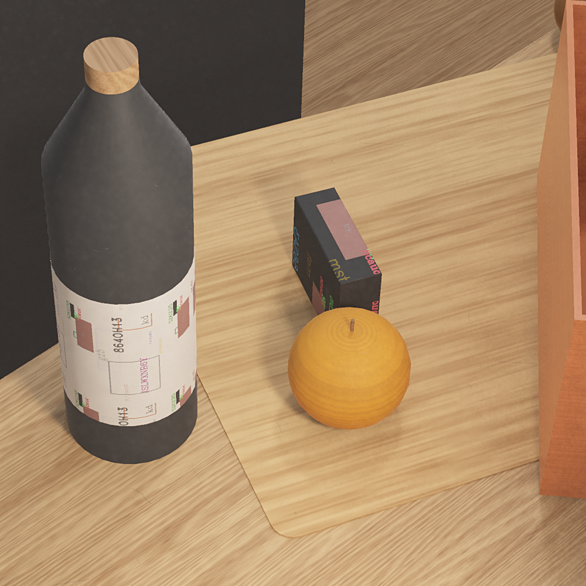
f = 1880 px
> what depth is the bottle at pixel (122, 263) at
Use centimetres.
109.6 centimetres
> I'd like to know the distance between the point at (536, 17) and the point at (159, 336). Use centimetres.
157.1 centimetres
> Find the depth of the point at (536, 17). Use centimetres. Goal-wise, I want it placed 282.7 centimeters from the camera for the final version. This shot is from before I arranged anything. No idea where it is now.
261.1 centimetres
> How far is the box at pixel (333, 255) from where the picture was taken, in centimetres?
127 centimetres
